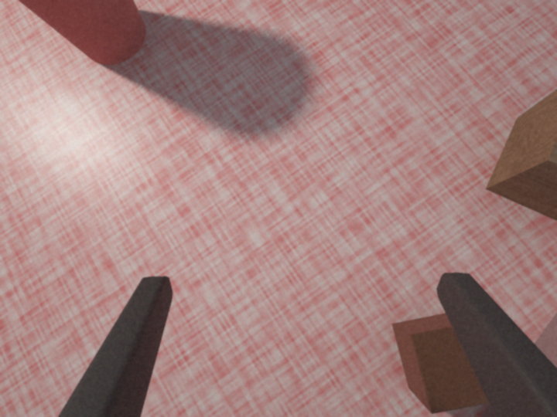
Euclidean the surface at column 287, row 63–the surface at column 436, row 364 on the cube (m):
0.2
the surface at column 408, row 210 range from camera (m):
0.198
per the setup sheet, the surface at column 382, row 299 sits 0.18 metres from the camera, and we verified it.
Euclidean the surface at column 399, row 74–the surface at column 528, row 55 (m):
0.079
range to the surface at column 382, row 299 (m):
0.18
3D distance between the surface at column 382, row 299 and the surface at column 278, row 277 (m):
0.059
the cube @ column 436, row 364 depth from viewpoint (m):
0.142
